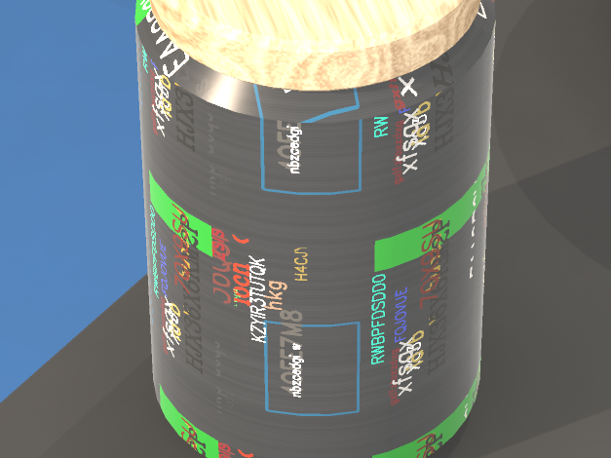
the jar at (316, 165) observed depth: 74.7 centimetres
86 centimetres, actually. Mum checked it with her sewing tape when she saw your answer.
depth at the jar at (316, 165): 86 centimetres
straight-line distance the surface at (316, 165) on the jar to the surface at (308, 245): 2.9 centimetres
